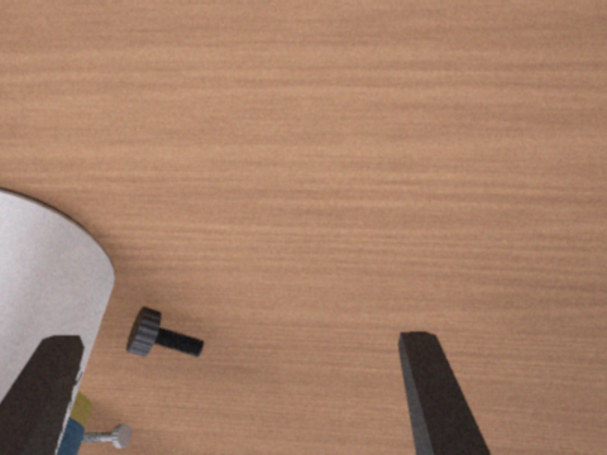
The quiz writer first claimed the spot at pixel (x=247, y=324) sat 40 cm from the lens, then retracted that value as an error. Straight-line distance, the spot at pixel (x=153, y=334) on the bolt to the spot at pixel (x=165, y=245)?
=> 4.5 cm
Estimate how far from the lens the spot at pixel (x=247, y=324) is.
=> 22.3 cm
